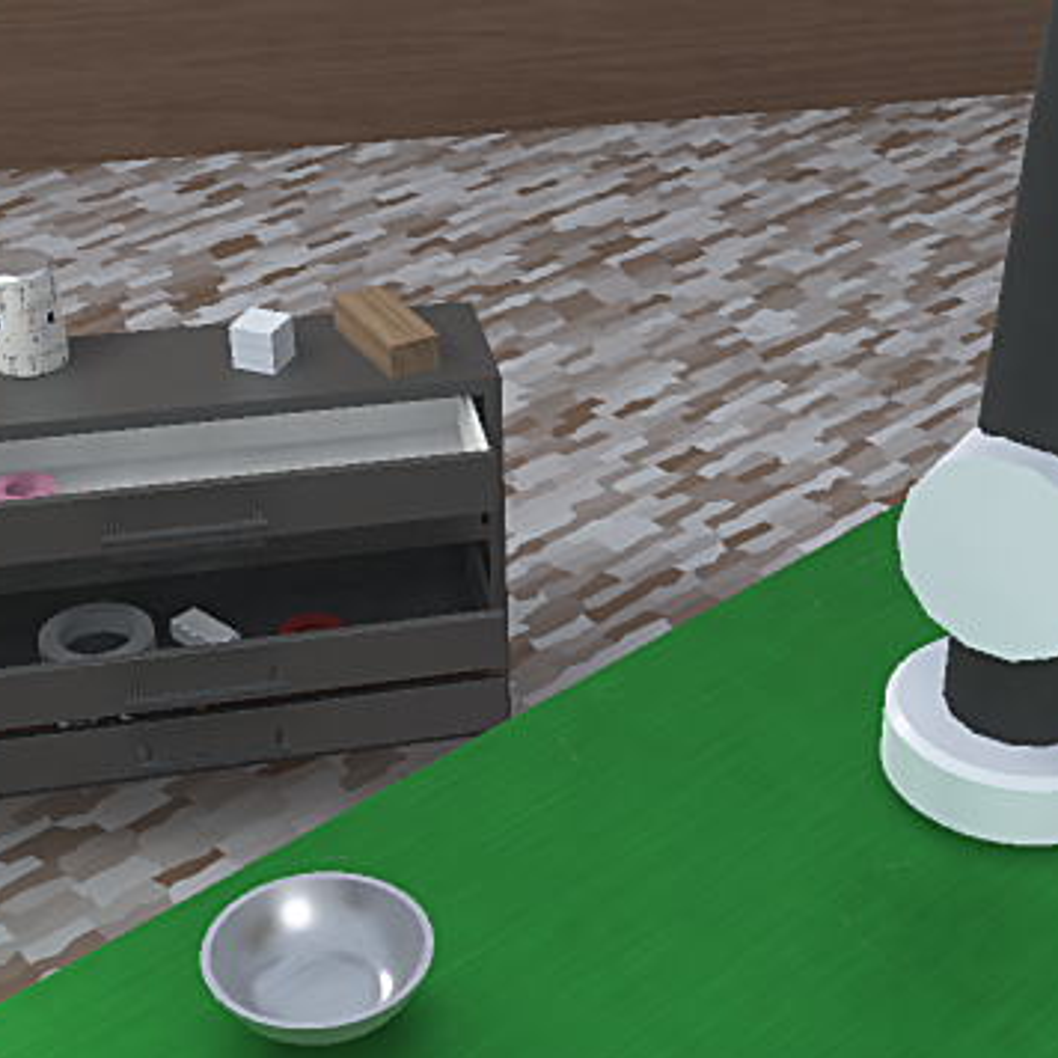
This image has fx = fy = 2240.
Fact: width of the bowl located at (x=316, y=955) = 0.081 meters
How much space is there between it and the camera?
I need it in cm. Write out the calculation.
True size = 8.1 cm (given)
Opposite edges: (203, 959), (429, 959)
Size in the image = 429 − 203 = 226 px
Distance = focal length × true size / size in the image = 2240 × 8.1 / 226 = 80.3 cm
